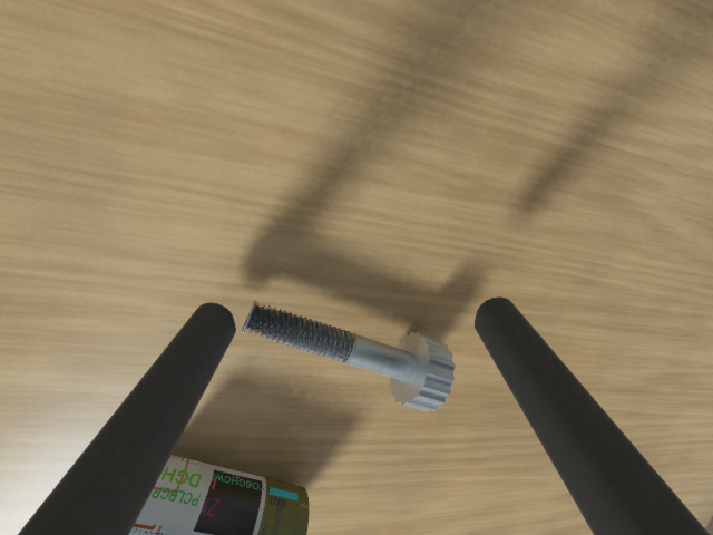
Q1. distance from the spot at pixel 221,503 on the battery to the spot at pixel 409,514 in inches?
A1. 4.2 inches.

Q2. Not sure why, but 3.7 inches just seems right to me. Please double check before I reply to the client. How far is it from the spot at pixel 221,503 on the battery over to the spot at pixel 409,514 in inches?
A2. 4.2 inches.

